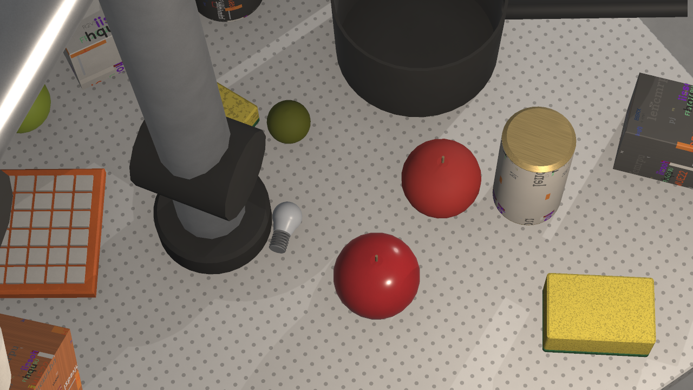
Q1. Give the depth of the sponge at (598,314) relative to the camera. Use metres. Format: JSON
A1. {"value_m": 1.27}

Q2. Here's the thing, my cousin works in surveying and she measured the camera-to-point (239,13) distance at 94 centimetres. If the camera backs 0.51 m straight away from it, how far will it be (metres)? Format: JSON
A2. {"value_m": 1.45}

